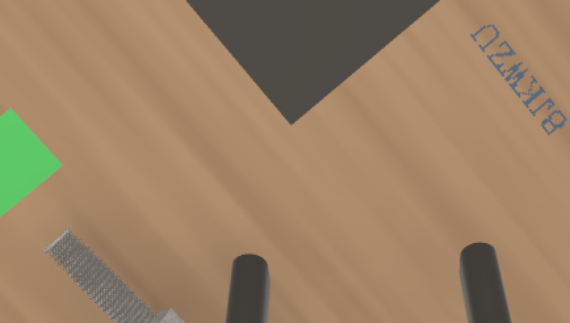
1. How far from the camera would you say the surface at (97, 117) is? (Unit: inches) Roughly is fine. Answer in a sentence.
The range from the camera to the surface at (97, 117) is 6 inches.
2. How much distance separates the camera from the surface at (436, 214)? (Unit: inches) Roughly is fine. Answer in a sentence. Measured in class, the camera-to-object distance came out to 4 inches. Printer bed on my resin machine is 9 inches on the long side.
The distance between the lens and the surface at (436, 214) is 4 inches.
